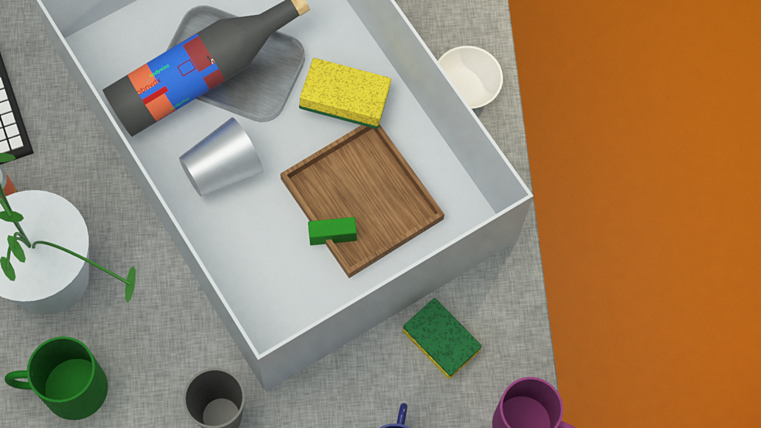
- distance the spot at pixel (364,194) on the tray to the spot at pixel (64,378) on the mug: 0.47 m
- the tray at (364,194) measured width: 0.13 m
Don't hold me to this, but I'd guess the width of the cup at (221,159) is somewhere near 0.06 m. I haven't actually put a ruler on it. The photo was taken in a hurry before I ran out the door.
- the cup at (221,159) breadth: 0.1 m
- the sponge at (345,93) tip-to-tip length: 0.11 m
